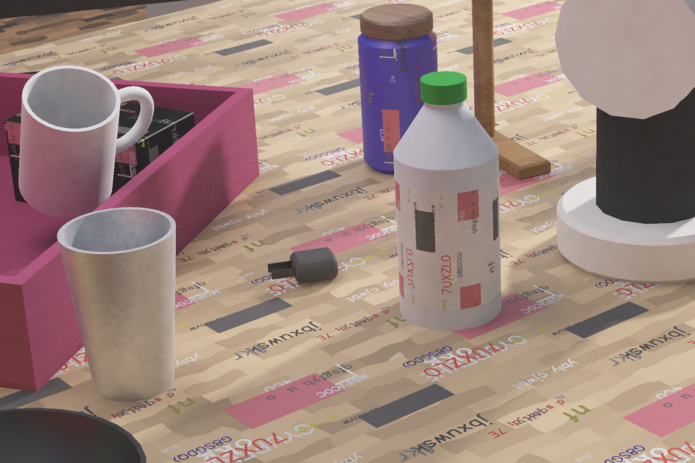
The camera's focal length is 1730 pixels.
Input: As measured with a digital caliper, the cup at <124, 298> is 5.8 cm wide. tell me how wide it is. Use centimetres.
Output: 5.8 cm
